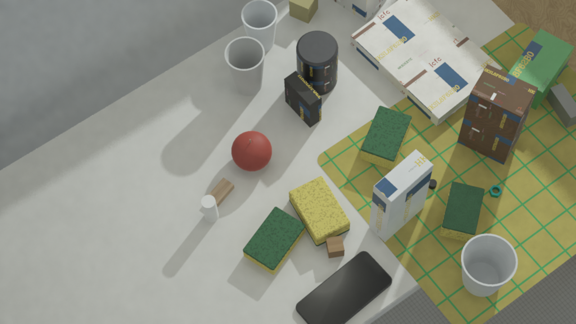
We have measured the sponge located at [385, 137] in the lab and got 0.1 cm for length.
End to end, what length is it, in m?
0.1 cm can't be right. It looks like about 0.1 meters.
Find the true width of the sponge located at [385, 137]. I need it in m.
about 0.06 meters
